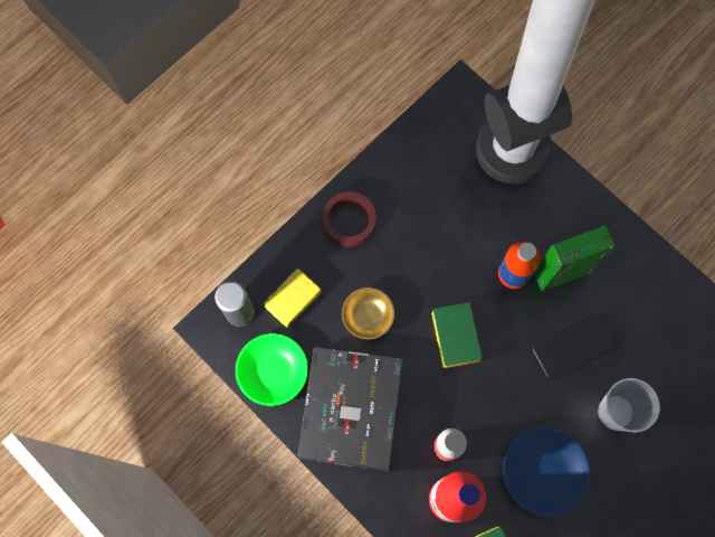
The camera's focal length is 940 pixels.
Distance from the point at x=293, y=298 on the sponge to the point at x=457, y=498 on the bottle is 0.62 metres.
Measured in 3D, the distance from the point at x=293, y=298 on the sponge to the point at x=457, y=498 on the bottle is 0.62 metres.
